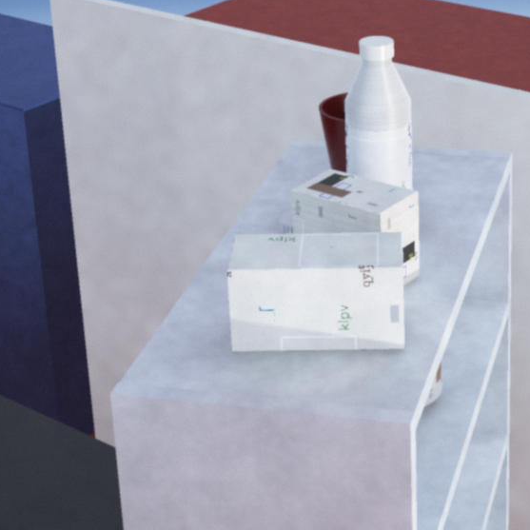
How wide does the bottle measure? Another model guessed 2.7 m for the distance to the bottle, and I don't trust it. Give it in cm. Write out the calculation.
Depth ~ 140.7 cm
Edge pixels: (346, 114), (410, 112)
Apparent size = sqrt((410 - 346)**2 + (114 - 112)**2) = 64 px
Focal length ~ 1600 px
Actual size = depth * apparent size / focal length = 140.7 * 64 / 1600 = 5.6 cm
